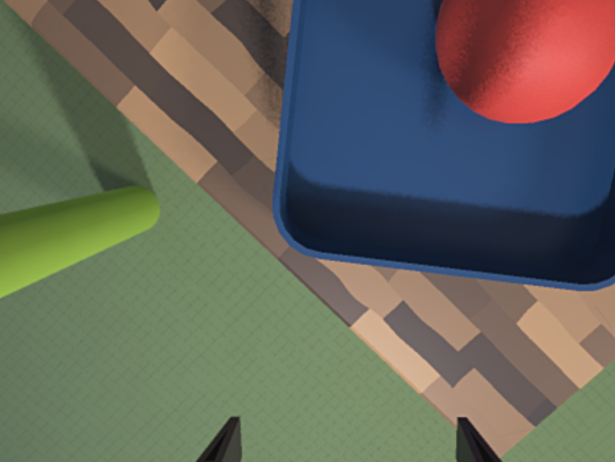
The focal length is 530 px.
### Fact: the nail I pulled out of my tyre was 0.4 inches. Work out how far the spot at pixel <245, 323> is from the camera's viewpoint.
~42.6 inches

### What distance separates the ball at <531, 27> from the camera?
~6.6 inches

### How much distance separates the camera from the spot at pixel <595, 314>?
~10 inches

